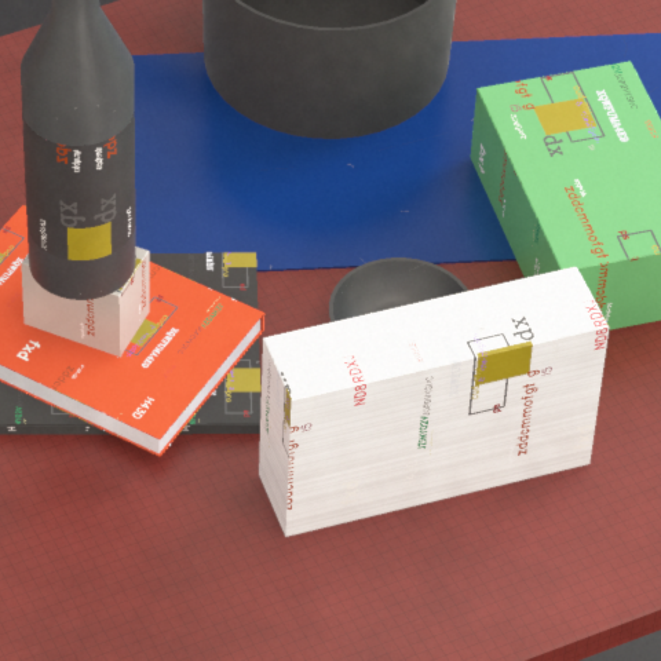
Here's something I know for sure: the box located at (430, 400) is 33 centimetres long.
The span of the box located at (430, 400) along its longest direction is 33 centimetres.
